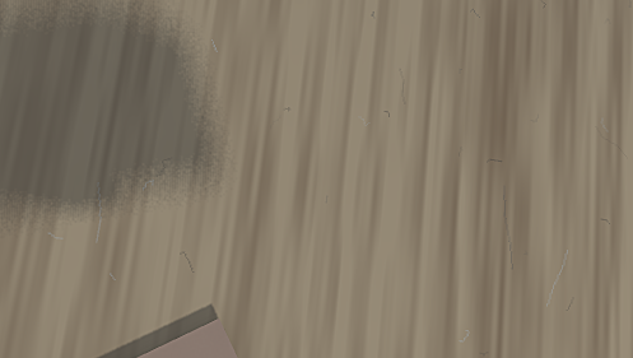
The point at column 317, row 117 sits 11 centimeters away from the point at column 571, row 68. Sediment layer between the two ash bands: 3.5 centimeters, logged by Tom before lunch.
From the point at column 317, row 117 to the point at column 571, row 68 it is 11 centimeters.
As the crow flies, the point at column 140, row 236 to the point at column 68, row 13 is 8.8 centimeters.
